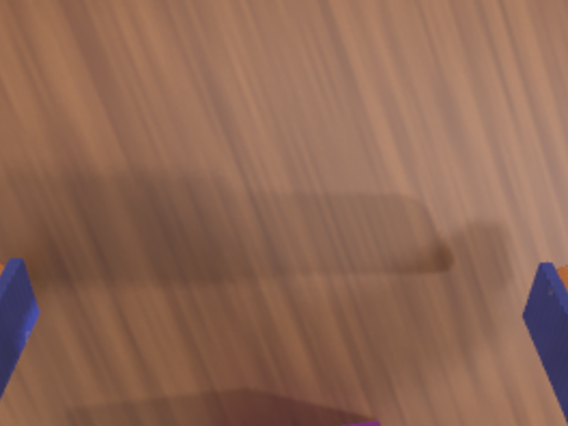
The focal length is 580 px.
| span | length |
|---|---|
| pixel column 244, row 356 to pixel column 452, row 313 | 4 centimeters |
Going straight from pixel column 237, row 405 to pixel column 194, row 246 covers 3 centimeters.
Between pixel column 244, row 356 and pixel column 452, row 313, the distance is 4 centimeters.
